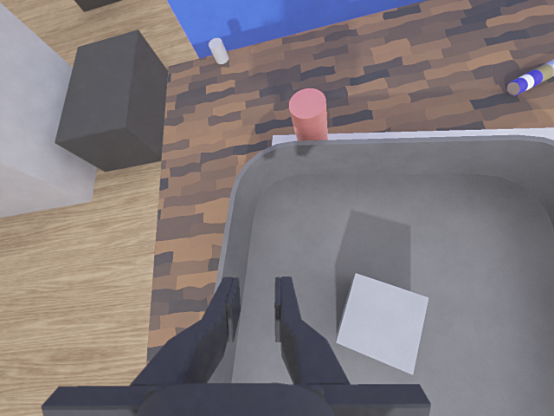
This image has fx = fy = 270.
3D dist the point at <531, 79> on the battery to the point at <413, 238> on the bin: 192 mm
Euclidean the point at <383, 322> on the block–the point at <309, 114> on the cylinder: 163 mm
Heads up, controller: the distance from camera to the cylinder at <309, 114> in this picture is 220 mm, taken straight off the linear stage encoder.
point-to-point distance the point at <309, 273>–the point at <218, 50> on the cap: 300 mm
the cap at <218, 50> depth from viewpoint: 349 mm
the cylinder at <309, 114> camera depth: 220 mm
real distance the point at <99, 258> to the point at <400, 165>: 1297 mm
